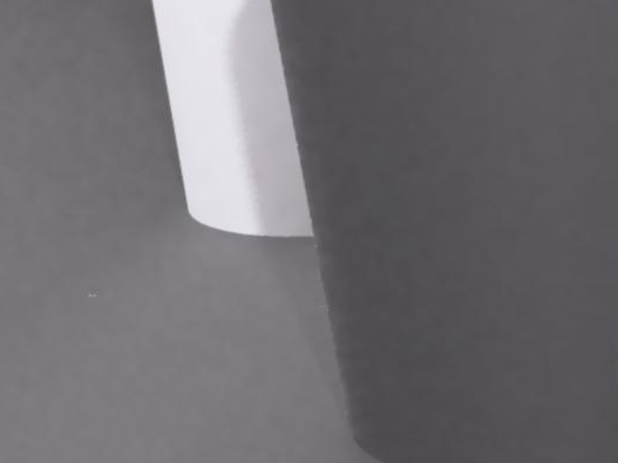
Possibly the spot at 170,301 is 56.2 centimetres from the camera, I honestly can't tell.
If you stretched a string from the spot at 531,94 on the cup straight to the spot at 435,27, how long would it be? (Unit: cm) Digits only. 1.5
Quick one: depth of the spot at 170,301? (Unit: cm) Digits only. 42.1
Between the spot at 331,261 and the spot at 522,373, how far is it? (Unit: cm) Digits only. 3.3
